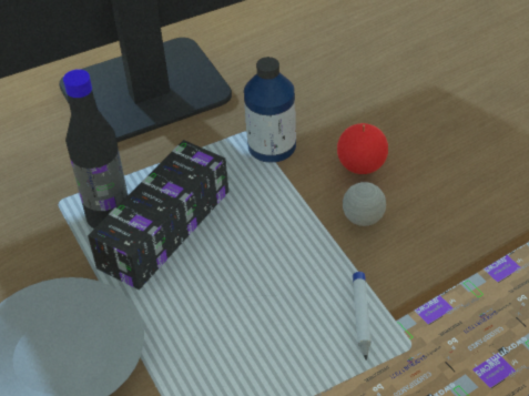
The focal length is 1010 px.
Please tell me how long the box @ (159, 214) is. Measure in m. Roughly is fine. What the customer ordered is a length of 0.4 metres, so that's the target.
0.21
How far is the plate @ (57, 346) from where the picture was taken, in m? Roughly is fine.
1.2
